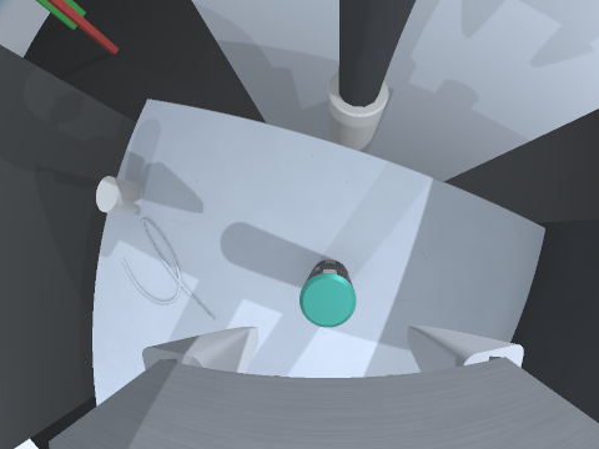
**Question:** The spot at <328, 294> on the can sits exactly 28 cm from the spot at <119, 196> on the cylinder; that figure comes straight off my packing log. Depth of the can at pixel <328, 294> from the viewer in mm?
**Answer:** 195

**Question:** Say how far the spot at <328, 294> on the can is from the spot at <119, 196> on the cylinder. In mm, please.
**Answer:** 280

